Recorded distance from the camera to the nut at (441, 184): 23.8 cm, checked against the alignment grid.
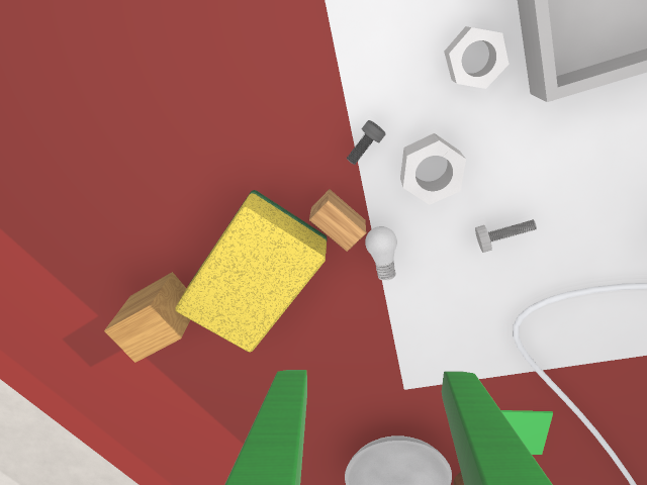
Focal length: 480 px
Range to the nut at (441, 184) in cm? 23.8
